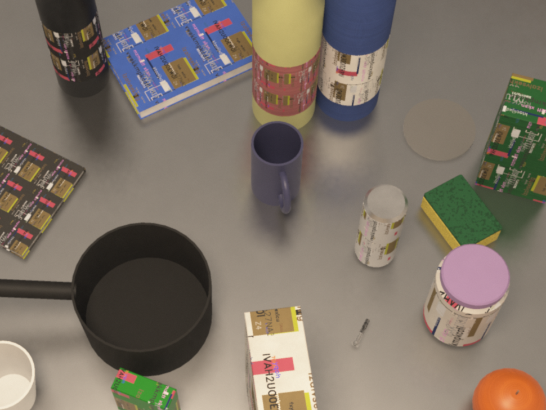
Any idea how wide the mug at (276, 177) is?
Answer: About 0.2 ft.
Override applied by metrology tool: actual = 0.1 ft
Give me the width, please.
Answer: It's 0.1 ft, as stated.
